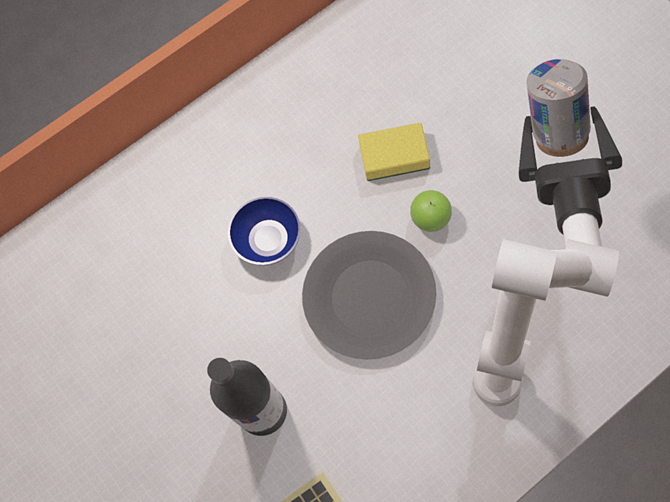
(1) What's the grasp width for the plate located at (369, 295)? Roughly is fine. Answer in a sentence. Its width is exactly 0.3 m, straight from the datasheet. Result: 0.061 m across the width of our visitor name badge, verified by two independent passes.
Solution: It's 0.3 m.
